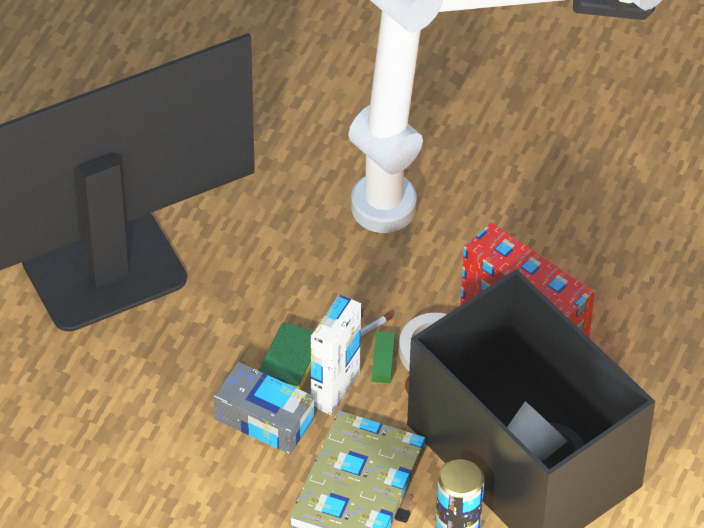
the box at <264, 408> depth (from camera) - 4.5 metres
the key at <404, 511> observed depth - 4.5 metres
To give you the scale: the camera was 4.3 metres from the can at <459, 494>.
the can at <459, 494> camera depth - 4.3 metres
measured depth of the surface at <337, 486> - 4.4 metres
